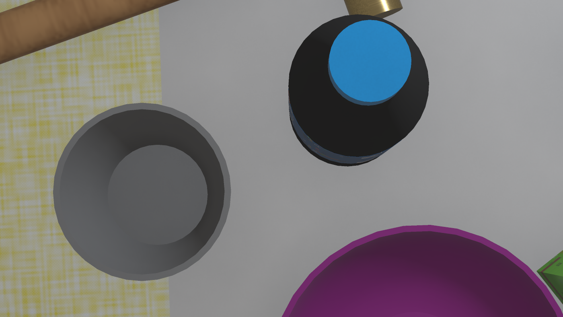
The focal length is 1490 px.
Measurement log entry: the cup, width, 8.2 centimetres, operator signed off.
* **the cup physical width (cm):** 8.2
